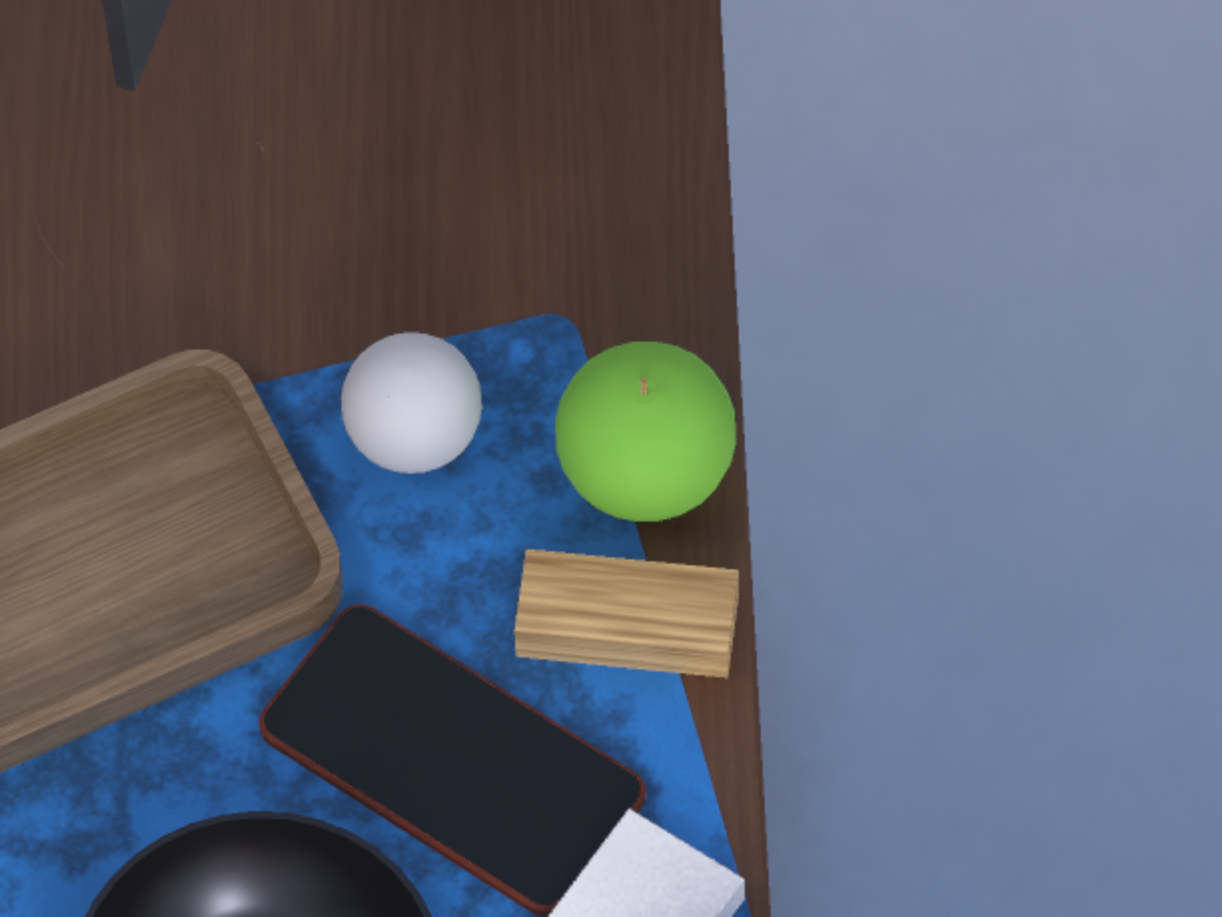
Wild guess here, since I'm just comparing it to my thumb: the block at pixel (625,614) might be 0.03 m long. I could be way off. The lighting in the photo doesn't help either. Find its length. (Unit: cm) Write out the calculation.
Distance ~ 280.4 cm
Edges: (519, 602), (734, 624)
Size in the image = sqrt((734 - 519)**2 + (624 - 602)**2) = 216 px
Focal length ~ 7060 px
Physical size = distance * size in the image / focal length = 280.4 * 216 / 7060 = 8.6 cm
